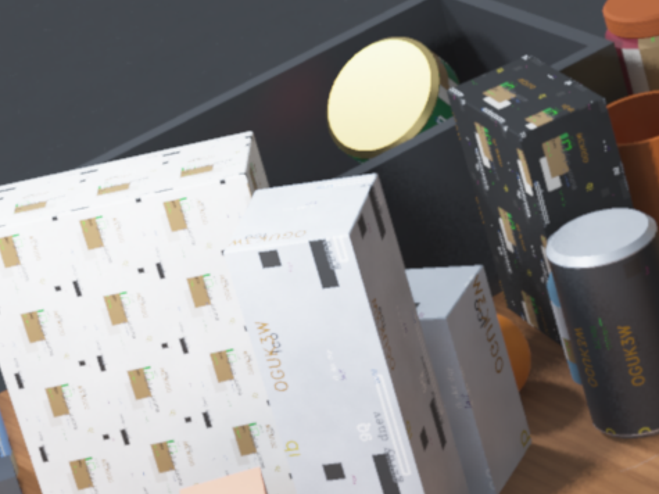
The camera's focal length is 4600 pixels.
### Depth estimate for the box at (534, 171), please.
9 ft

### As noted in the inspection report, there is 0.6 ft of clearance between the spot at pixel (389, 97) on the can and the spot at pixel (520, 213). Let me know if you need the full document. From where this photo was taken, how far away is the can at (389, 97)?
10.1 ft

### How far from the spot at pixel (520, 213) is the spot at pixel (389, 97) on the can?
0.6 ft

